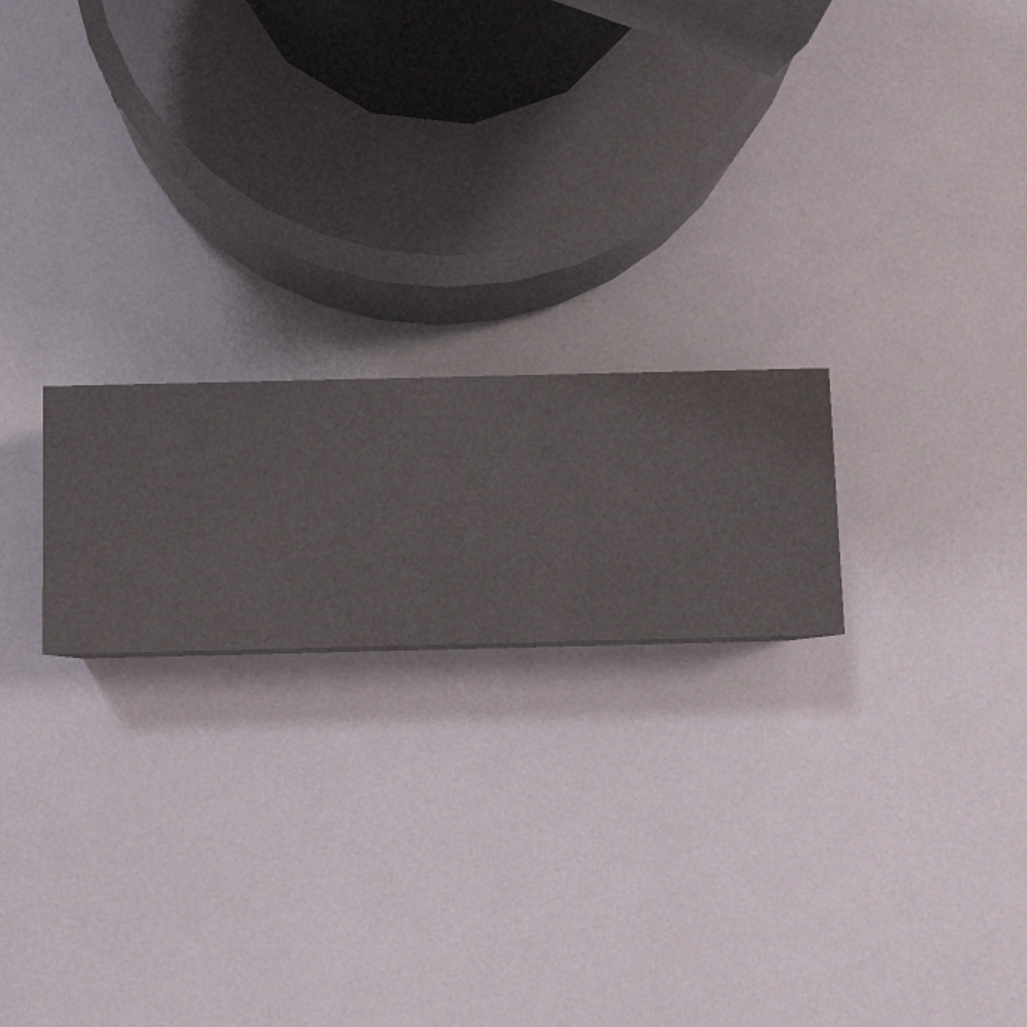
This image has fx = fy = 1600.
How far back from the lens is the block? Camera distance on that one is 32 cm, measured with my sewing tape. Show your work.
Distance from the camera ~ 32.0 cm (as stated)
Answer: 32.0 cm
